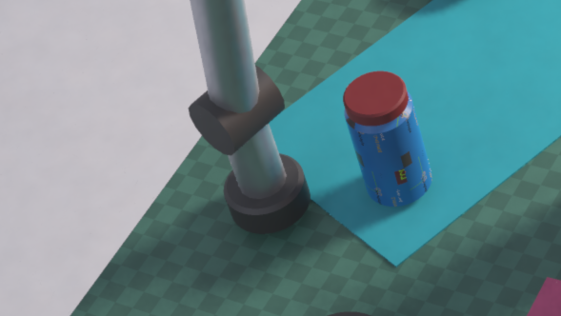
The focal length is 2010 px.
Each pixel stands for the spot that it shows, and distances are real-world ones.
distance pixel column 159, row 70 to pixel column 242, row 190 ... 3.8 ft
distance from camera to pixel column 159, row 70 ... 9.7 ft
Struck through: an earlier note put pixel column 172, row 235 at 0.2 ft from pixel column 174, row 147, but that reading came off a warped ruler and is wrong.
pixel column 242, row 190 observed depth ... 6 ft
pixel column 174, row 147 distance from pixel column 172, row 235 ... 3.2 ft
